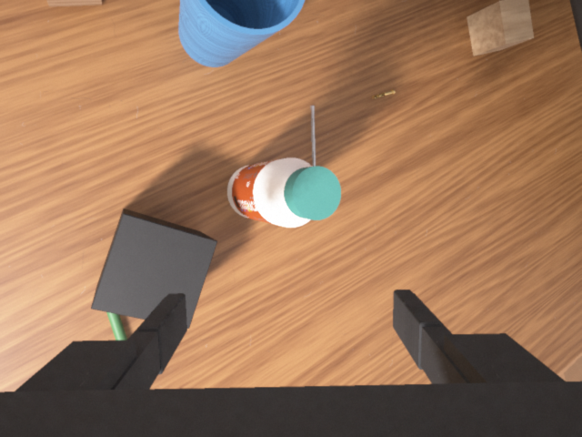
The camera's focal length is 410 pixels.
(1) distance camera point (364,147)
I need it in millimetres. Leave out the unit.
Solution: 373
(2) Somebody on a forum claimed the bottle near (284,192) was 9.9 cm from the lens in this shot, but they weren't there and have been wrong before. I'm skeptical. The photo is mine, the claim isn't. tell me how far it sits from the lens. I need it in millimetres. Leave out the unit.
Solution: 231
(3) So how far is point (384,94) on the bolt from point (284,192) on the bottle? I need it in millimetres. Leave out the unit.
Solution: 195
